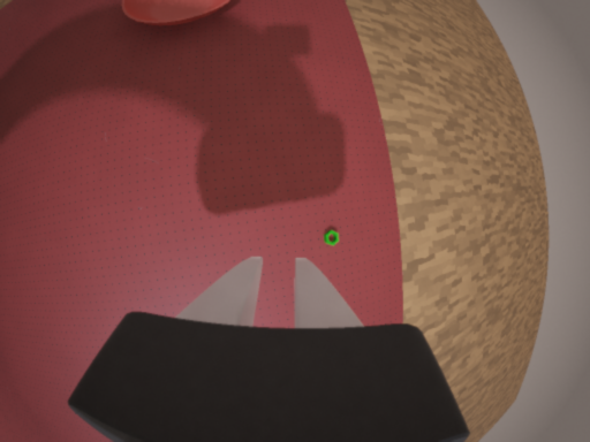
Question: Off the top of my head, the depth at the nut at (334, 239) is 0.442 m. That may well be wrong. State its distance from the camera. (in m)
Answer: 0.234 m.

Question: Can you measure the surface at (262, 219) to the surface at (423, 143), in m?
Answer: 1.47 m.

